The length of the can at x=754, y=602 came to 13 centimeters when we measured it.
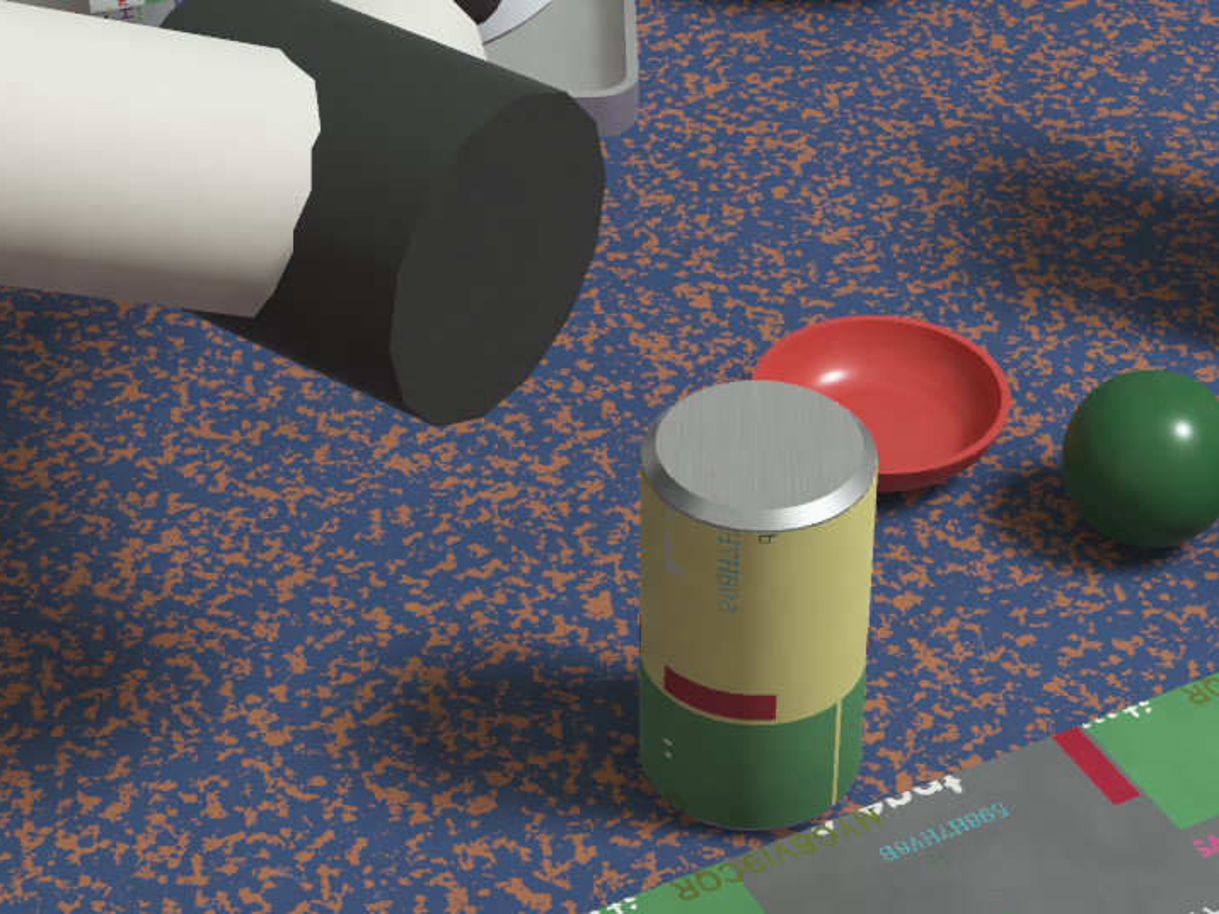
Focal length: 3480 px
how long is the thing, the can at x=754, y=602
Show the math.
Actual span = 13.0 cm (from the question)
No estimate is needed, so the answer is 13.0 cm.
